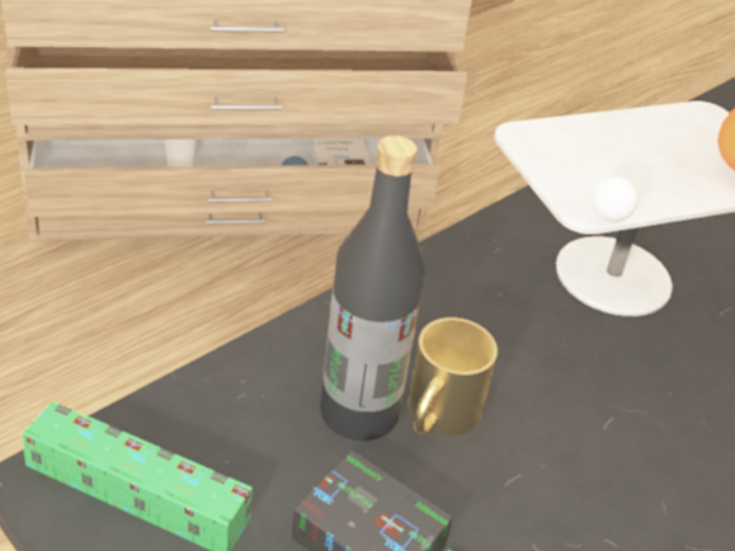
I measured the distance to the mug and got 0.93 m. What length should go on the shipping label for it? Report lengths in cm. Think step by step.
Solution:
Depth ≈ 93.0 cm (from the question)
Opposite edges: (441, 435), (463, 319)
Apparent span = √((463 - 441)² + (435 - 319)²) = 118 px
Focal length ≈ 990 px
Physical span = depth × apparent span / focal length = 93.0 × 118 / 990 = 11.1 cm
